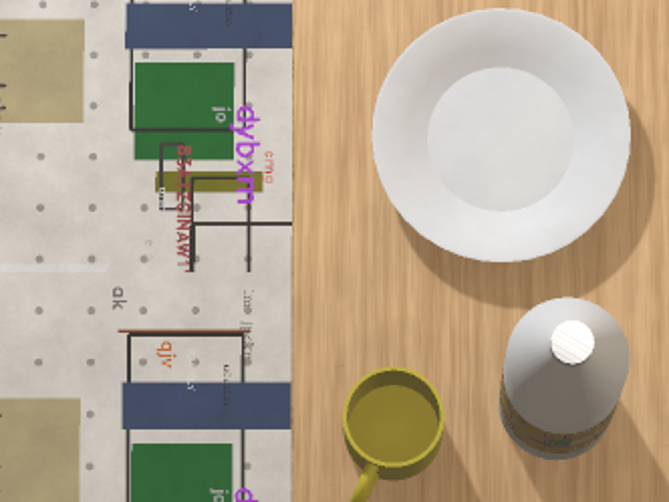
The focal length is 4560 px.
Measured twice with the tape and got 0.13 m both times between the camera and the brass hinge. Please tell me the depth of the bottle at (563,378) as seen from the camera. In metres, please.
3.2 m
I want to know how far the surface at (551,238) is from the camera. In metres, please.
3.48 m
